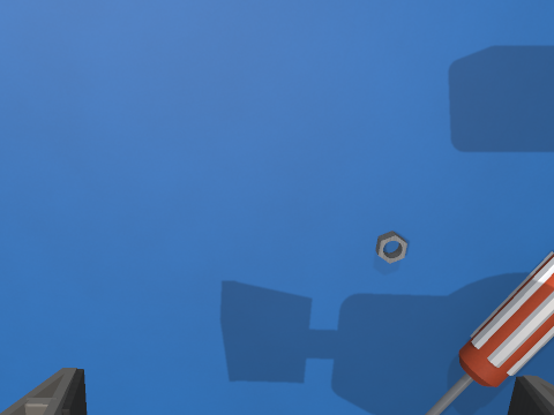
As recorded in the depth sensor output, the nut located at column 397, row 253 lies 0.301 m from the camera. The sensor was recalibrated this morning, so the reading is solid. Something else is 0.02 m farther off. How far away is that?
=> Going by the figure you gave, it's 0.321 m.
